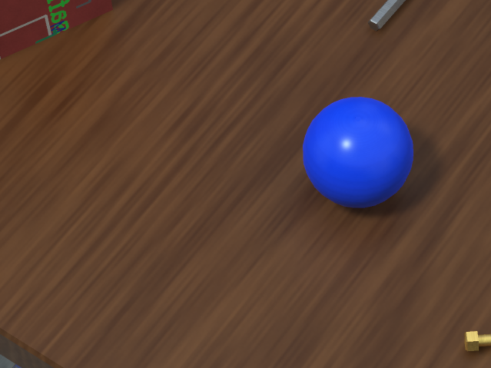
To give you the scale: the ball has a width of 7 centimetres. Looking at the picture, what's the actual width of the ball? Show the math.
Real size = 7.0 cm (from the question)
Answer: 7.0 cm
